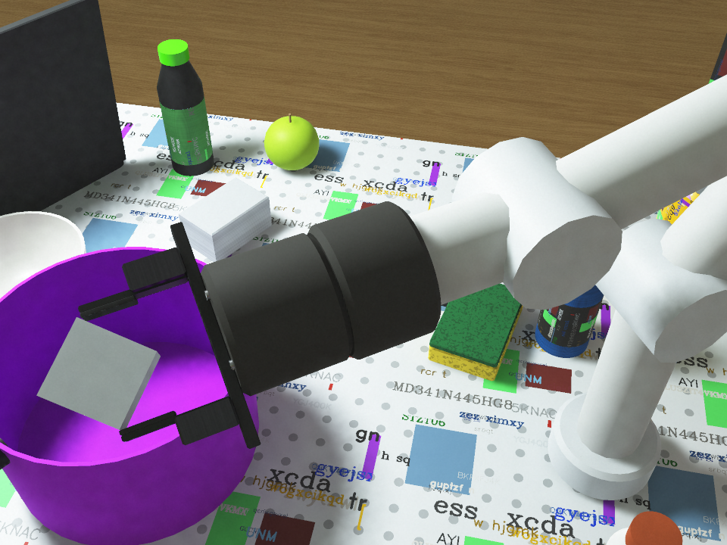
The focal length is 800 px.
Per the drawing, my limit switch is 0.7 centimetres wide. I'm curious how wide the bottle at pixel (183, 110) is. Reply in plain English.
It's about 4.5 centimetres across.
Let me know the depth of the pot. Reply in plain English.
Maybe 64.7 centimetres.
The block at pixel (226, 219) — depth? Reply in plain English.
I'd estimate 77.4 centimetres.
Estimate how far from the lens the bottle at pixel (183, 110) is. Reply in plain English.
It's roughly 82.7 centimetres from the lens.
